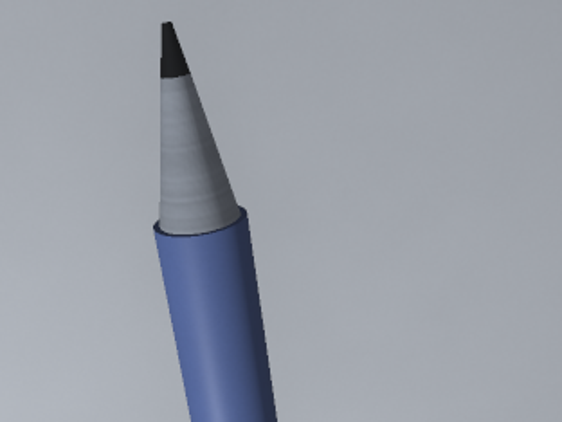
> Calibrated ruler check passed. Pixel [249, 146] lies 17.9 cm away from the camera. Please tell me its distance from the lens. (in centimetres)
17.9
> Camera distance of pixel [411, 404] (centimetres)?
20.4
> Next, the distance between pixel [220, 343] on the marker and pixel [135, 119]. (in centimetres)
5.4
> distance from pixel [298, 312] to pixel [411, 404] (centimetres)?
4
